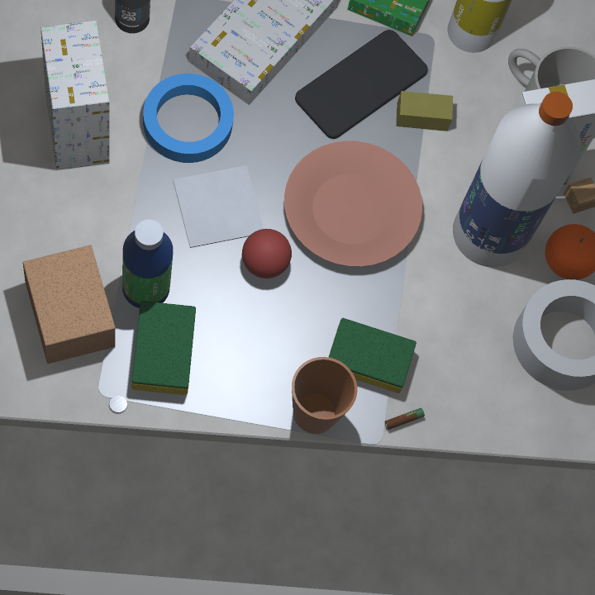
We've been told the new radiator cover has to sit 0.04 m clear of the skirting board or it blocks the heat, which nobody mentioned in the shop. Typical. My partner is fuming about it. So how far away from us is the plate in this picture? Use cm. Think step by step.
True span ≈ 15.9 cm
Edge pixels: (284, 203), (421, 203)
Span in the image = 421 - 284 = 137 px
Focal length ≈ 1650 px
Distance from the camera = focal length * true span / span in the image = 1650 * 15.9 / 137 = 191.5 cm
